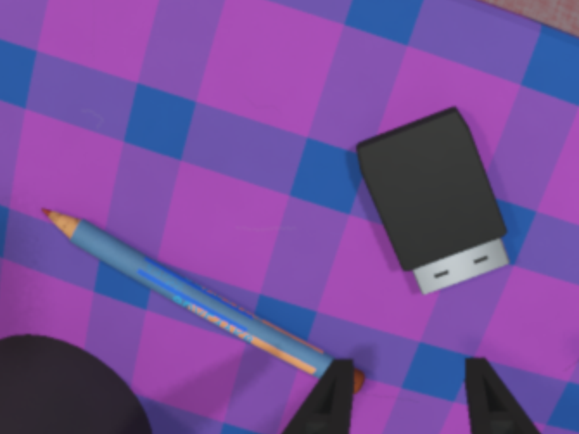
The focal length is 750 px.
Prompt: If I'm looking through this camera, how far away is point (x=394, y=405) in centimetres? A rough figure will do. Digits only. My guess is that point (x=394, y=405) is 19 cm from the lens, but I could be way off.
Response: 22

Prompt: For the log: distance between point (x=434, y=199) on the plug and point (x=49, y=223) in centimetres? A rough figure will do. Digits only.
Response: 11

